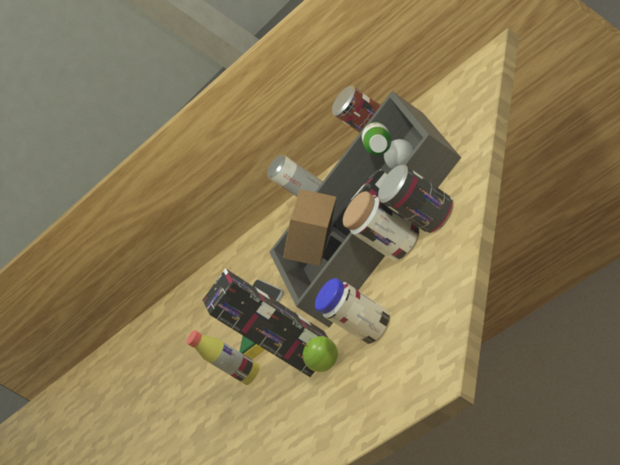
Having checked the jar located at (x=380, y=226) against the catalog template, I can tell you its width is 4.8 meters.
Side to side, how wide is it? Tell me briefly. I think there's been a mix-up: it looks like 0.07 meters, not 4.8 meters.
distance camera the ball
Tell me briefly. Close to 3.32 meters.
